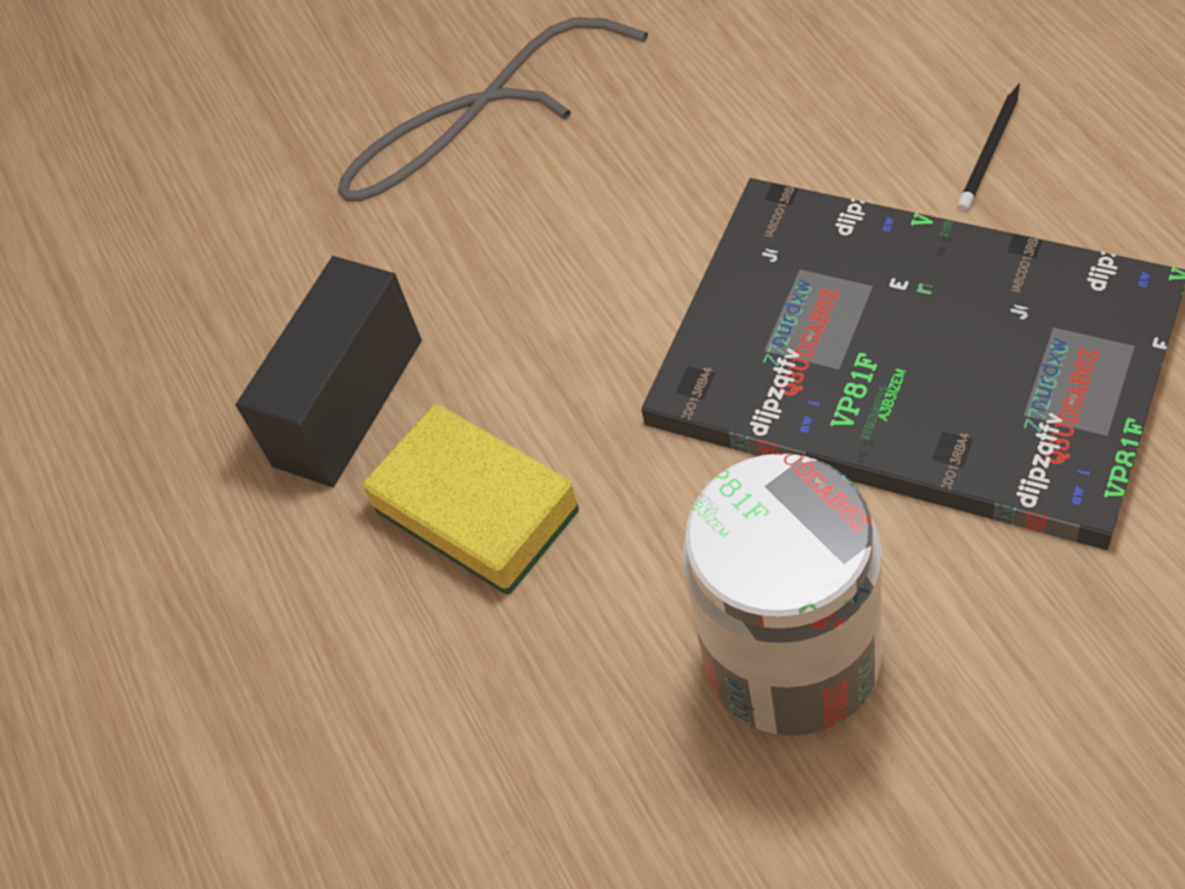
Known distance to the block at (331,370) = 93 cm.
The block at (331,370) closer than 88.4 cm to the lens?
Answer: No.
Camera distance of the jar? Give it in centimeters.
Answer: About 73.3 cm.
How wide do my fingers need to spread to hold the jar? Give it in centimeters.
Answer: About 9 cm.
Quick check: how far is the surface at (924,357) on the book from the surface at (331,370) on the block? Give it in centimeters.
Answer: About 34.3 cm.
